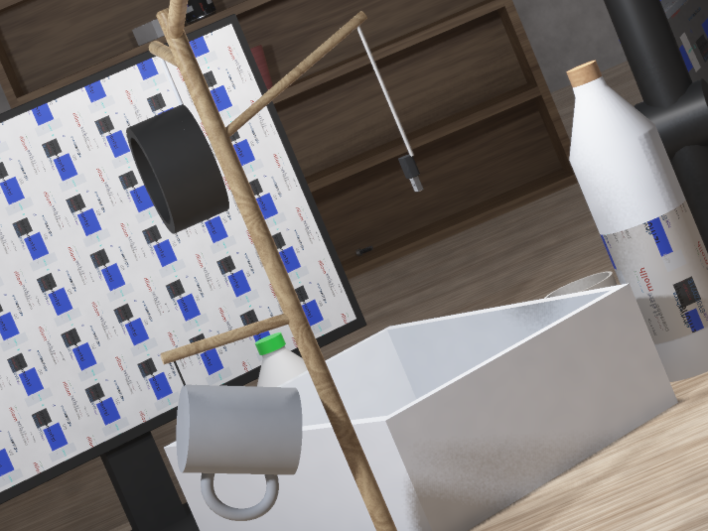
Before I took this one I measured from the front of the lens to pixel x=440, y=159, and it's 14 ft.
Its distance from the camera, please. 14 ft
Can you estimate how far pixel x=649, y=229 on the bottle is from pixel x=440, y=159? 6.2 ft
